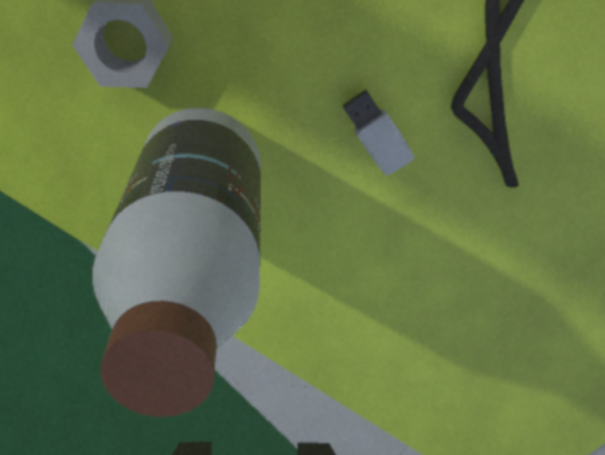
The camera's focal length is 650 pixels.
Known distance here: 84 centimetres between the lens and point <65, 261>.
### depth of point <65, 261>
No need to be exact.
84 centimetres

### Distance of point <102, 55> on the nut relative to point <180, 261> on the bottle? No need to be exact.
11 centimetres

